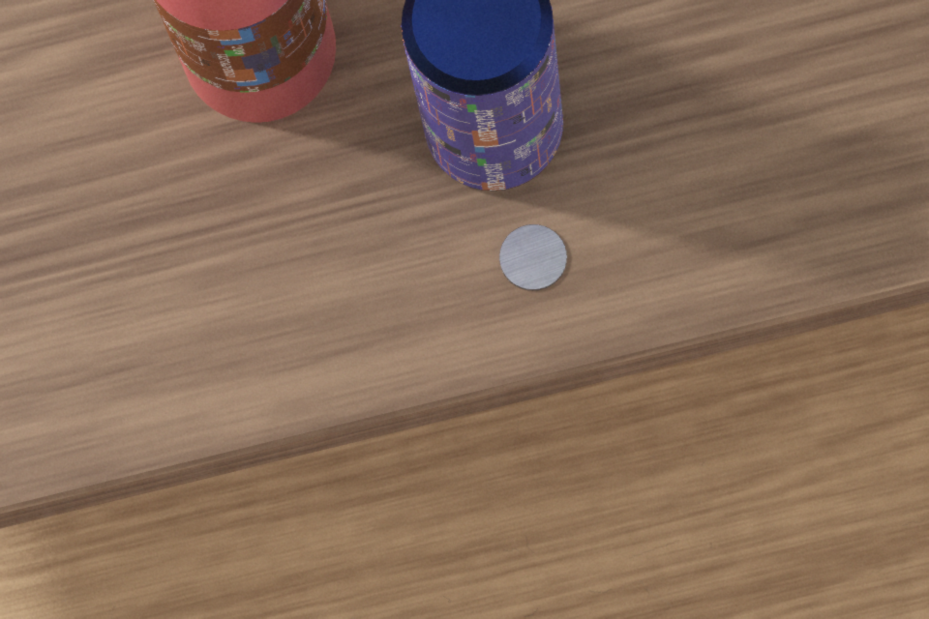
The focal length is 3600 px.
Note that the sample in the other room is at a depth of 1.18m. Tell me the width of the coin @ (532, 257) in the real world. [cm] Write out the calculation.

Distance from the camera ≈ 136.8 cm
Endpoints: (499, 257), (566, 257)
Apparent size = 566 - 499 = 67 px
Physical size = distance from the camera × apparent size / focal length = 136.8 × 67 / 3600 = 2.5 cm
